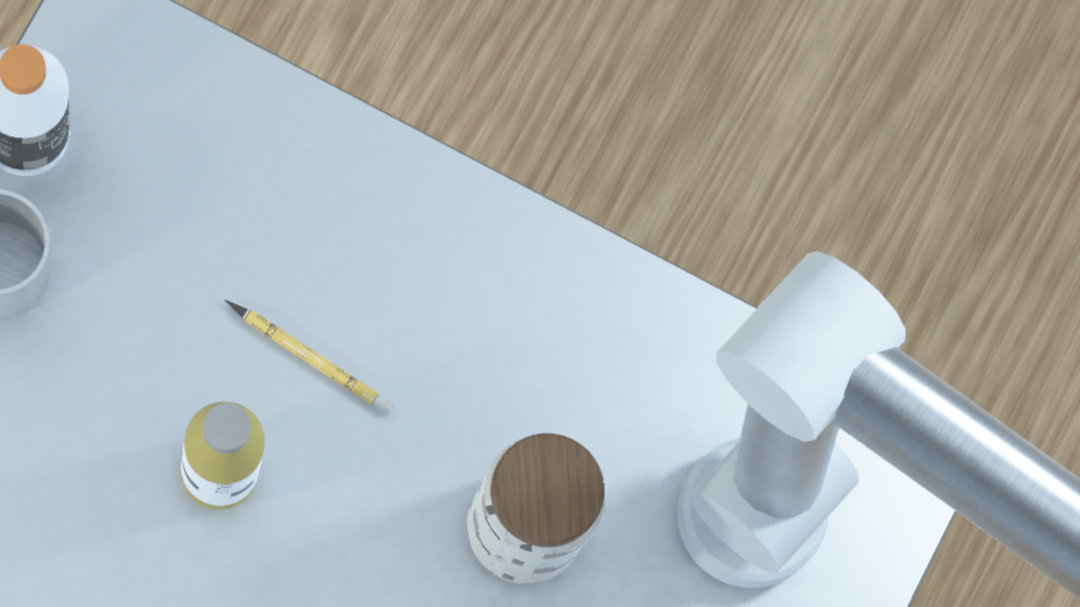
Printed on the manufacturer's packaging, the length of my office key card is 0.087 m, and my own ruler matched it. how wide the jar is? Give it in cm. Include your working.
Depth ≈ 247.2 cm
Edge pixels: (484, 477), (587, 539)
Apparent size = √((587 − 484)² + (539 − 477)²) = 120 px
Focal length ≈ 3910 px
Physical size = depth × apparent size ÷ focal length = 247.2 × 120 ÷ 3910 = 7.6 cm
